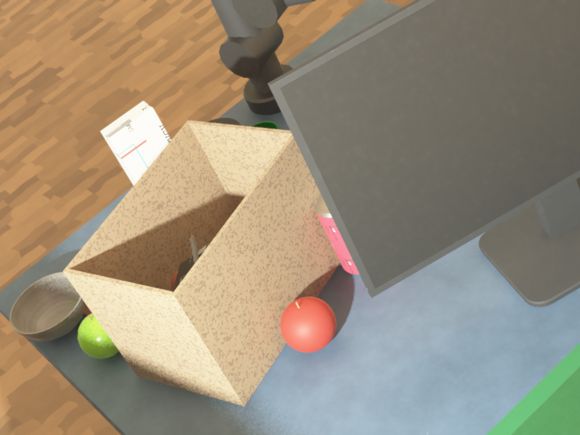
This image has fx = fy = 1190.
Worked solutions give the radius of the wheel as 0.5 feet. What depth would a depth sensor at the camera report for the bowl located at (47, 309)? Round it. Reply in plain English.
I'd say 6 feet.
